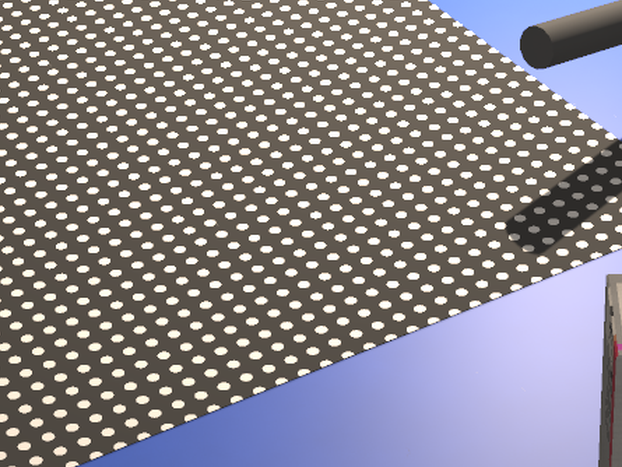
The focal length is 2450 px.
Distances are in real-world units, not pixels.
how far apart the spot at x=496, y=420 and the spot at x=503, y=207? about 163 millimeters
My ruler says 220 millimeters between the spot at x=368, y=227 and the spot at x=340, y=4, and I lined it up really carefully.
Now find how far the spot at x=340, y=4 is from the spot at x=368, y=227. 220 millimeters
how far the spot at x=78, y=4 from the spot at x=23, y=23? about 35 millimeters
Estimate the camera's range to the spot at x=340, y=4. about 1368 millimeters
